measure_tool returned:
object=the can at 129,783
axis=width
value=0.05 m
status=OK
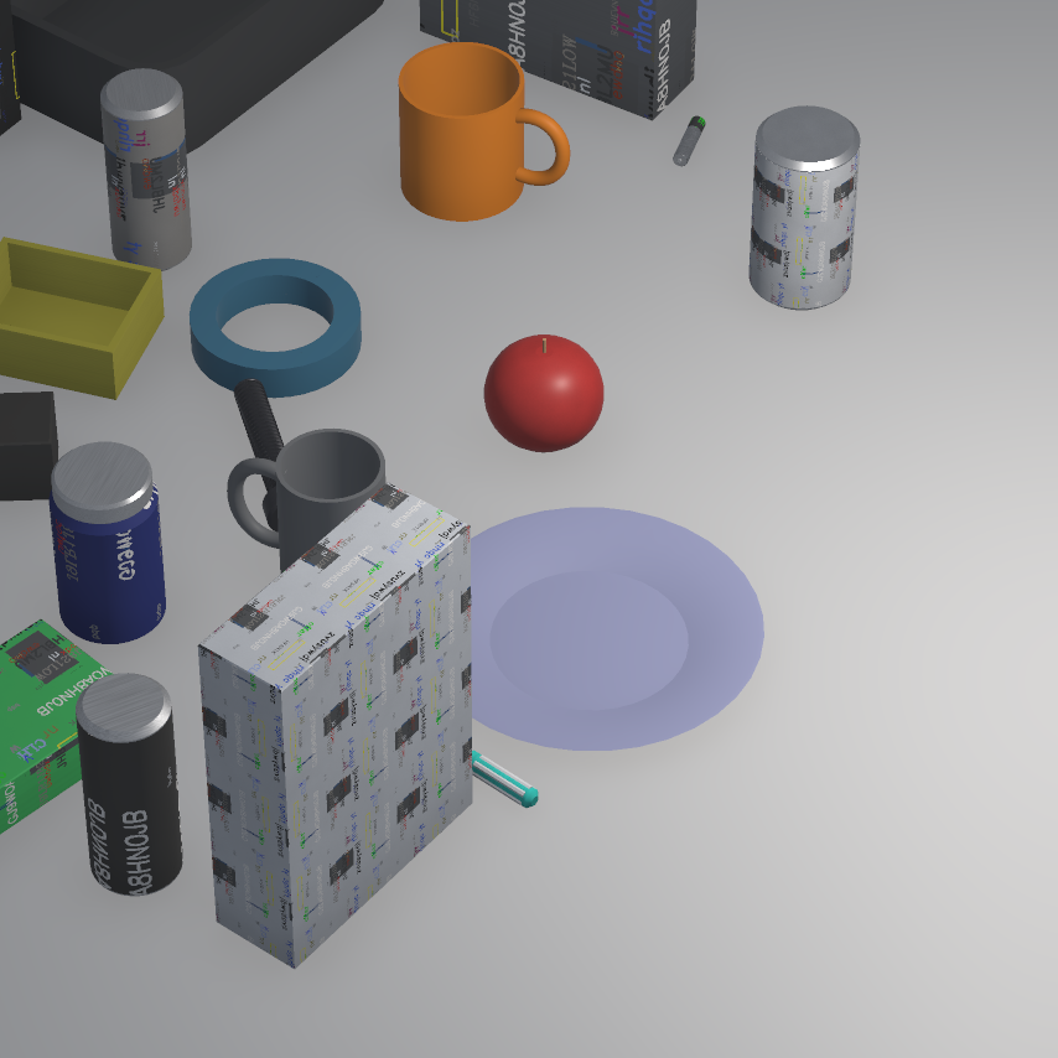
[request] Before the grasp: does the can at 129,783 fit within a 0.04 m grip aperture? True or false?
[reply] false
